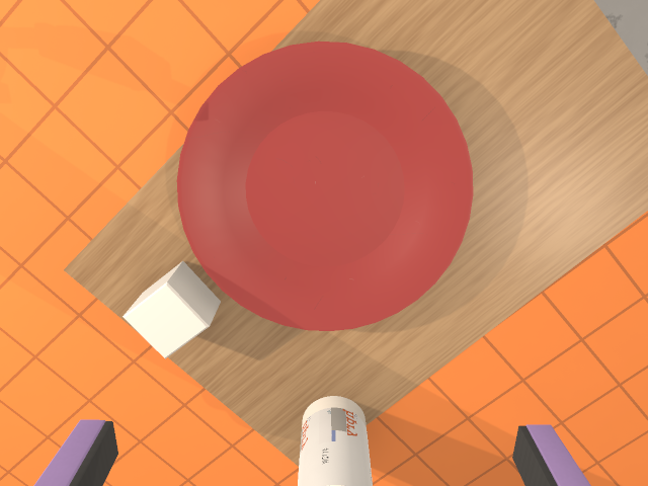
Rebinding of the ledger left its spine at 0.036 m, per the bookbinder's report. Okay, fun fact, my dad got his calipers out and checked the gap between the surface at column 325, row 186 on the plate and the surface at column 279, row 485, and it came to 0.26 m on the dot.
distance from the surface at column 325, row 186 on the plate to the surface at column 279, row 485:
0.26 m
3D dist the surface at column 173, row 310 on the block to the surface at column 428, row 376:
0.198 m
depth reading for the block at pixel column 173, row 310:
0.327 m
